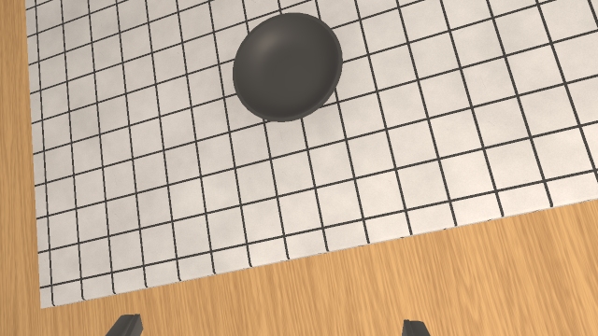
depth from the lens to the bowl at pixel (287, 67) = 38 centimetres
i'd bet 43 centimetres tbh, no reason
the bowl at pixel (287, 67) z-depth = 38 centimetres
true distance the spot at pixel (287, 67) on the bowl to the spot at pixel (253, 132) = 6 centimetres
